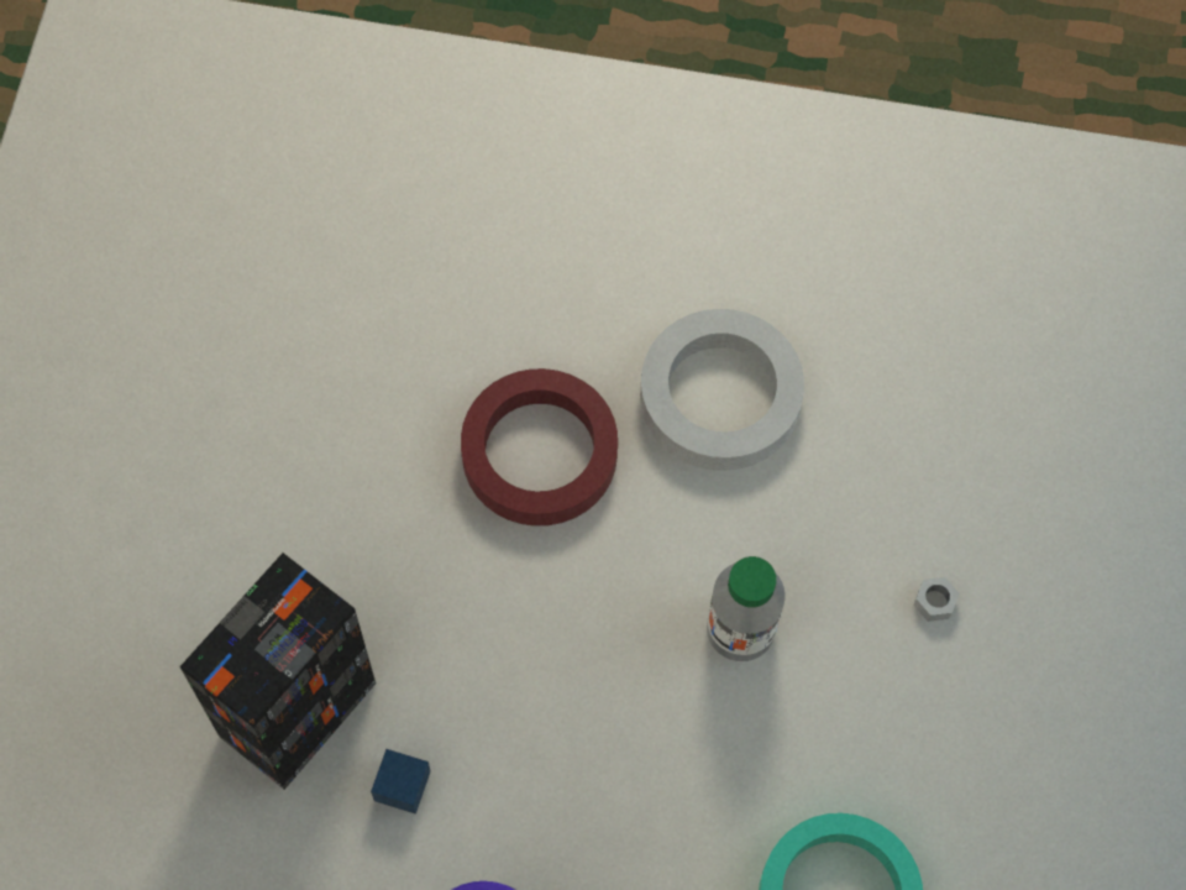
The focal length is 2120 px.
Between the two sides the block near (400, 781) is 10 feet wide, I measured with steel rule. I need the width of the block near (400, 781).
Roughly 0.1 feet. The 10 feet figure must have the wrong number or unit.
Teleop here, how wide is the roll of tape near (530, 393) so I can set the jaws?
0.4 feet.
